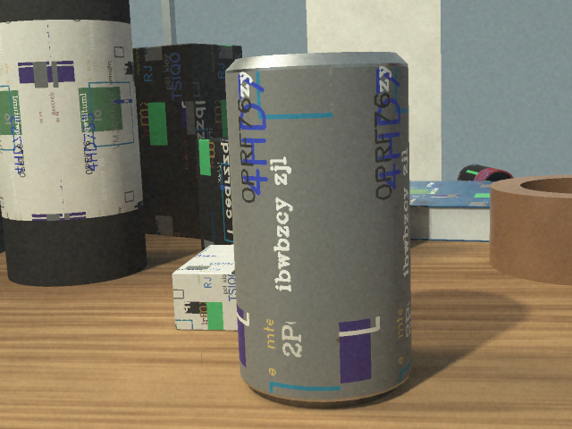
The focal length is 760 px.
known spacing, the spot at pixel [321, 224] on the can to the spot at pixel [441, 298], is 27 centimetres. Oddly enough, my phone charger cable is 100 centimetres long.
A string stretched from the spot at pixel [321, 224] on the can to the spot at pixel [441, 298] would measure 27 centimetres.
